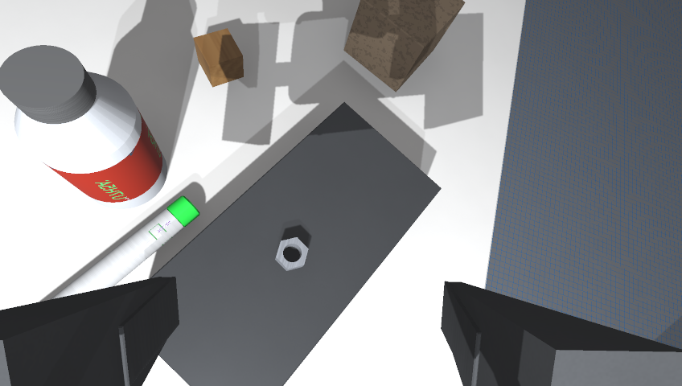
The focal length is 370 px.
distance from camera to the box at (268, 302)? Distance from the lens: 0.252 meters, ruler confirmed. Depth: 0.252 meters.
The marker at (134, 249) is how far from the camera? Depth: 0.275 meters.
